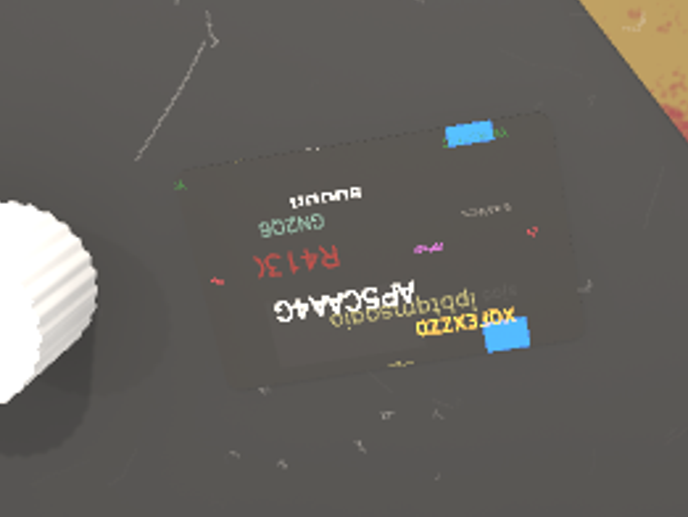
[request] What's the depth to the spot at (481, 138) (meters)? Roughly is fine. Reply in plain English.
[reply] I'd say 0.24 m.
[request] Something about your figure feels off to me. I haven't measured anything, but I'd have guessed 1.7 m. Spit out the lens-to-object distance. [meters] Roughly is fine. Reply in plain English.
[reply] Roughly 0.24 m from the viewpoint.
